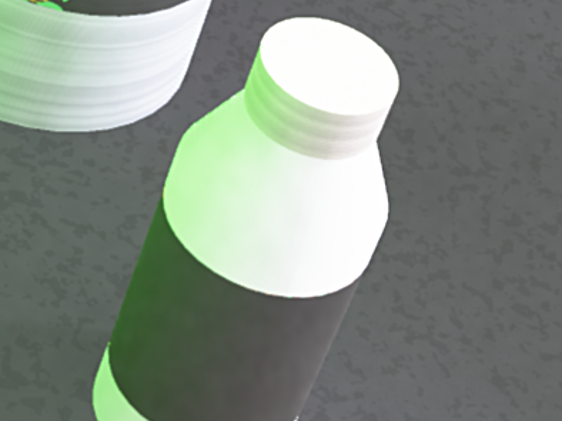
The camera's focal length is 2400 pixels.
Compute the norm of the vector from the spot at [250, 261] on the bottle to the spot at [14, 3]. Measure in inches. Around 5 in.
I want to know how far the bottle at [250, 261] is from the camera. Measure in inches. Around 20 in.
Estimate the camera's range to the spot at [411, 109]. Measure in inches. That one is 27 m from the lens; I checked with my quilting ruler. That 27 m doesn't fit this picture. I'd estimate 27 in.
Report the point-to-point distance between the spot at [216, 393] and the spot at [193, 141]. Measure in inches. Around 2 in.
